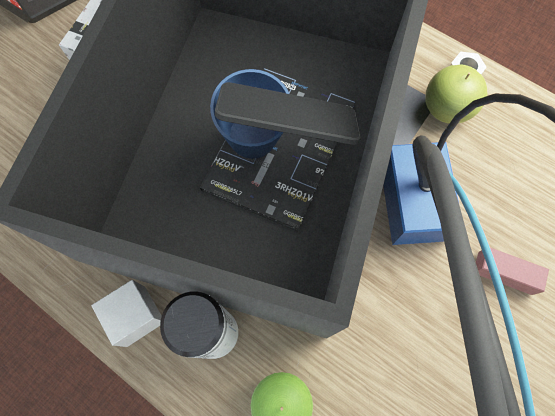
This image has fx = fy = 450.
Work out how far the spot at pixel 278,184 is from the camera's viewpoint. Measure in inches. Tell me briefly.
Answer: 21 inches or so.
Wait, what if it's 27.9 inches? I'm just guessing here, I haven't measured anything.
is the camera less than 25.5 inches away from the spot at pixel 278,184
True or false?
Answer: True
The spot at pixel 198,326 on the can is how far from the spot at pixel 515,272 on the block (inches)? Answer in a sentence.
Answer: My estimate is 13.6 inches.
